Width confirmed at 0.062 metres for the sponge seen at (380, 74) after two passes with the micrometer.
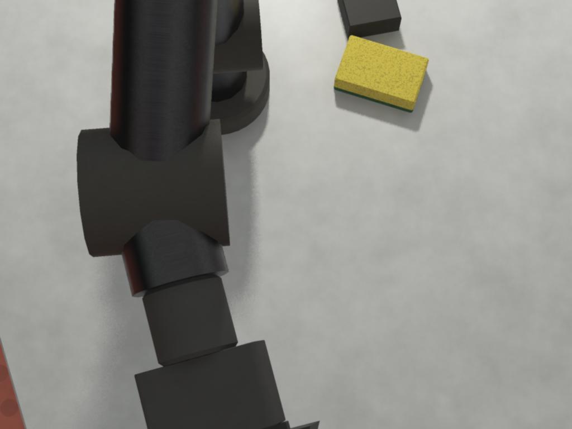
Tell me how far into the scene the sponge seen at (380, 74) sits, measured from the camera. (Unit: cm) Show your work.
True size ≈ 6.2 cm (your figure)
Opposite edges: (372, 100), (388, 46)
Size in the image = √((388 − 372)² + (100 − 46)²) = 56 px
Focal length ≈ 1090 px
Depth = focal length × true size ÷ size in the image = 1090 × 6.2 ÷ 56 = 120.7 cm
